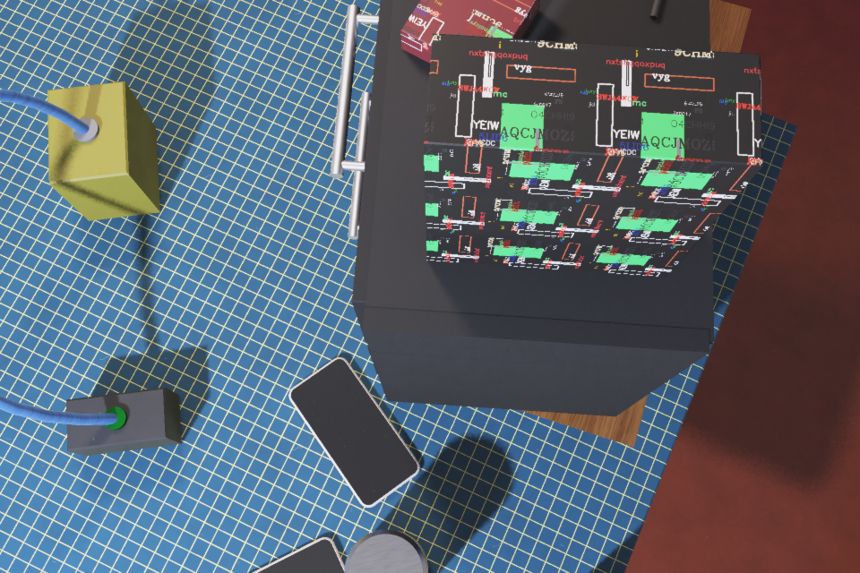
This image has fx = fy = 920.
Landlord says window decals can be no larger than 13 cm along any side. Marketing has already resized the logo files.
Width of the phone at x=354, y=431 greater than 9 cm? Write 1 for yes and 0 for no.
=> 0
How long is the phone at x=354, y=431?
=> 14.7 cm.
